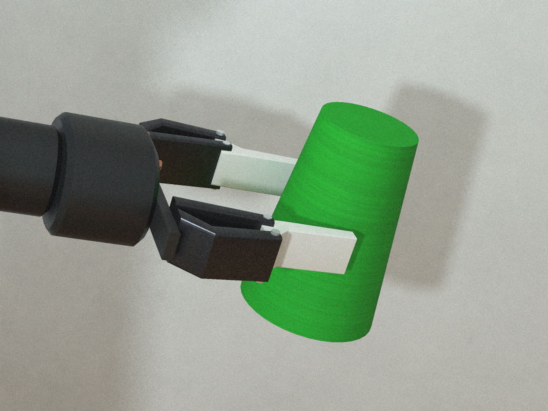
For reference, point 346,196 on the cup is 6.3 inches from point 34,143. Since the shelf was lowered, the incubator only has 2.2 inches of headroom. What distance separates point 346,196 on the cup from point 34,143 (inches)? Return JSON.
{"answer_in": 6.3}
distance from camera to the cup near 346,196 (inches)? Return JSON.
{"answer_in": 25.4}
